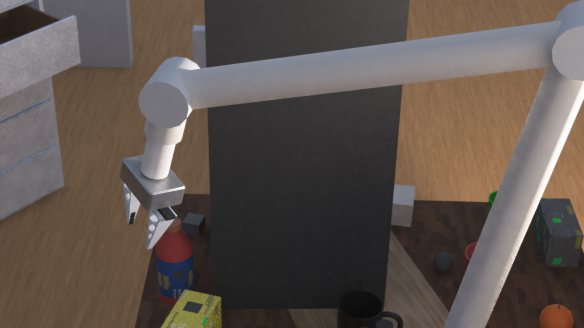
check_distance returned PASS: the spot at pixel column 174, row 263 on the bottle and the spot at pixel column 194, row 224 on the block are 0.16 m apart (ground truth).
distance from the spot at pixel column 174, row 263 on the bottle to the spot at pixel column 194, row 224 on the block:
0.16 m
